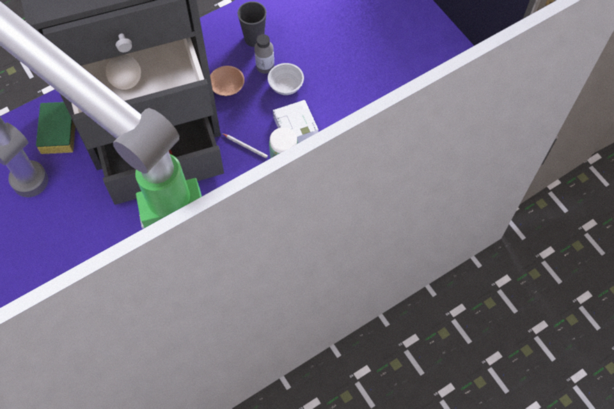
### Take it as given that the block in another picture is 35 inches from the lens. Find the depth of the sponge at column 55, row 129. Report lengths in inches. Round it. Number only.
71

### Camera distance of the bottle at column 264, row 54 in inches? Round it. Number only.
73

